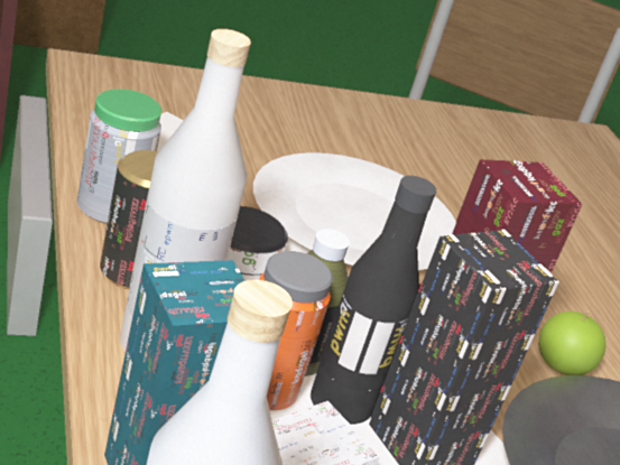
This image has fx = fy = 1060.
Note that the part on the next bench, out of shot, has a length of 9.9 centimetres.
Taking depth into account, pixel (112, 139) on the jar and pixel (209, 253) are 22.9 centimetres apart.
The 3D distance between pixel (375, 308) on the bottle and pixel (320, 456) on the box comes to 12.7 centimetres.
